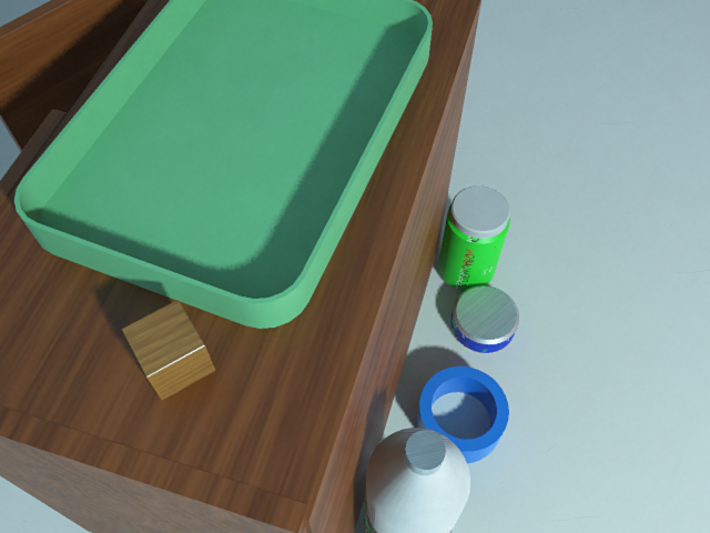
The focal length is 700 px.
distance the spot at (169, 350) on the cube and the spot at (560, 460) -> 22.8 in
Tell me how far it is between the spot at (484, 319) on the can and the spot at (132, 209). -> 20.3 in
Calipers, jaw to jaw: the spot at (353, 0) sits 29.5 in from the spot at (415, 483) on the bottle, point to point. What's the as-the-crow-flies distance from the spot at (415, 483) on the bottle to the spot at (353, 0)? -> 29.5 in
